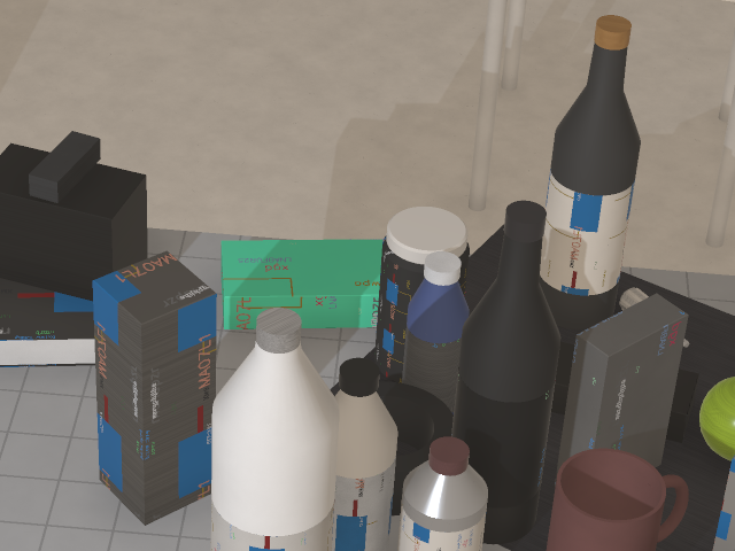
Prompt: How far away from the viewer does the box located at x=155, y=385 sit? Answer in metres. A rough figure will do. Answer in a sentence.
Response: Its depth is about 1.6 m.

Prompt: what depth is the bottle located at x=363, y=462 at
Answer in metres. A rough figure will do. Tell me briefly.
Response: Approximately 1.5 m.

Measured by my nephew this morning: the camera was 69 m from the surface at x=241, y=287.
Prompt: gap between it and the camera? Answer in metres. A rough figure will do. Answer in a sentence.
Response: It looks closer to 1.8 m, so I'd double-check that 69 m.

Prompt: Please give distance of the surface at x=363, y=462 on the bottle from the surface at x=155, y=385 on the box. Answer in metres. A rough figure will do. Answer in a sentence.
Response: I'd say 0.2 m.

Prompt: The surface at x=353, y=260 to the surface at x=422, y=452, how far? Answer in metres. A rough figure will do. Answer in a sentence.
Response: That's roughly 0.3 m.

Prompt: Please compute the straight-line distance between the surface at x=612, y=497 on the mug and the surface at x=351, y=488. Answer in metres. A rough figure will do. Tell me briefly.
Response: Approximately 0.2 m.

